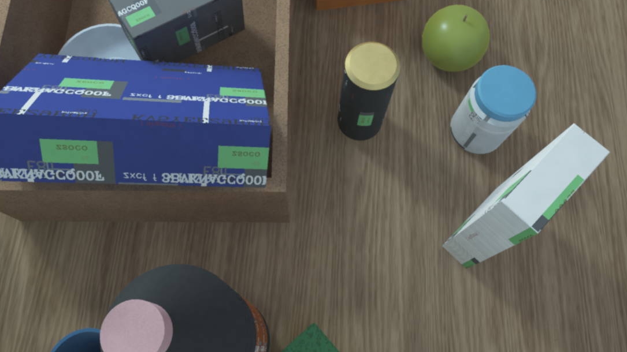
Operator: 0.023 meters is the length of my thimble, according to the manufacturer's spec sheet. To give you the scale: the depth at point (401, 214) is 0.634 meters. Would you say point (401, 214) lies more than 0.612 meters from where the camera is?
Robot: yep
